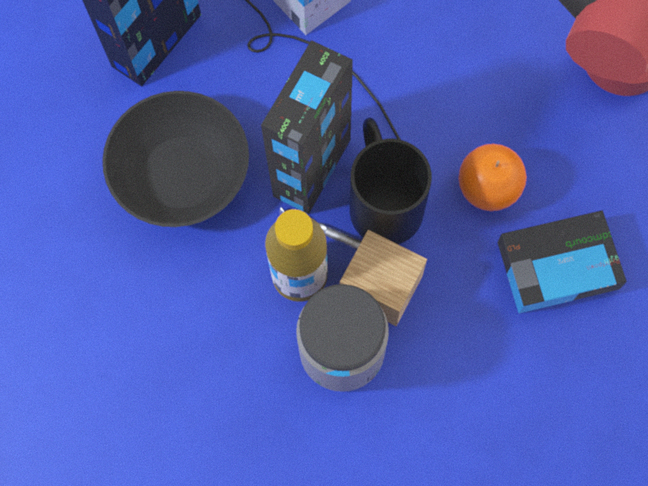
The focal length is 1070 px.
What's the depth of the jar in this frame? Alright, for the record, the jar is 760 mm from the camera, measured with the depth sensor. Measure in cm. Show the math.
Distance = 76.0 cm (from the question)
Answer: 76.0 cm
